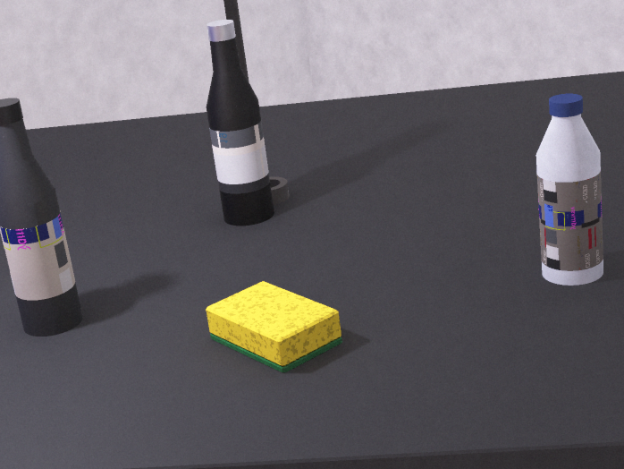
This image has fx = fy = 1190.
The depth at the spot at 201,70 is 3996 millimetres.
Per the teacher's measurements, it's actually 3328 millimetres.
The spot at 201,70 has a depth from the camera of 3328 millimetres.
